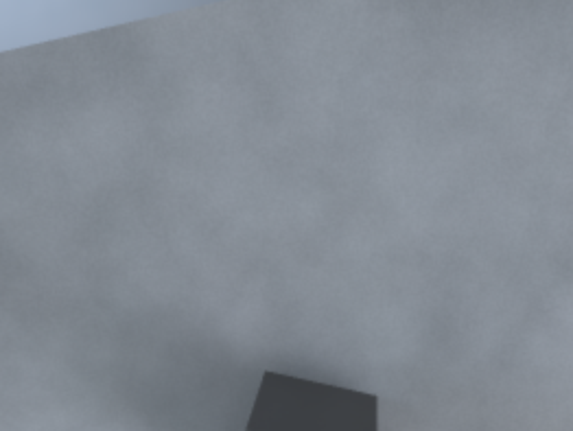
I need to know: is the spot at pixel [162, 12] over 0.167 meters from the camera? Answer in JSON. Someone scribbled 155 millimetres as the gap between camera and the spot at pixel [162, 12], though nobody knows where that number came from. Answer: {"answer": true}
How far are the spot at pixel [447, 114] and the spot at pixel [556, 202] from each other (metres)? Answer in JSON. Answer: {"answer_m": 0.039}
